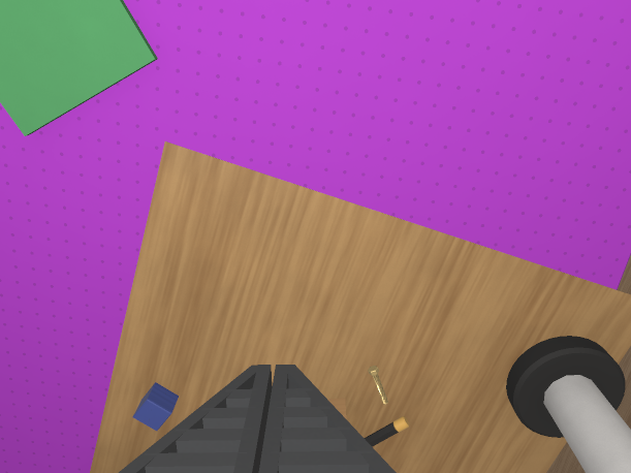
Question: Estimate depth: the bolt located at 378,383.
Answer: 42.4 centimetres.

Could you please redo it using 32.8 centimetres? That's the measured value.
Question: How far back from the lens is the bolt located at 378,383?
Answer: 32.8 centimetres.

